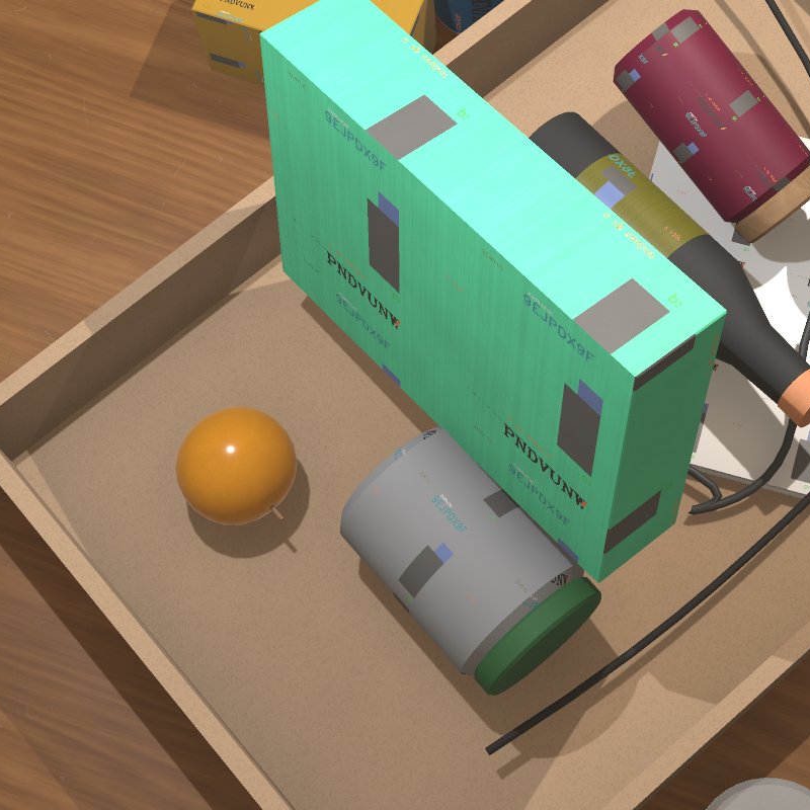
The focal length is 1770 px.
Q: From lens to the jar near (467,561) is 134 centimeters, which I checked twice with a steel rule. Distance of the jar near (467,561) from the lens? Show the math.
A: Depth = 134.0 cm (from the question)
There's nothing to calculate: the depth is 134.0 cm.
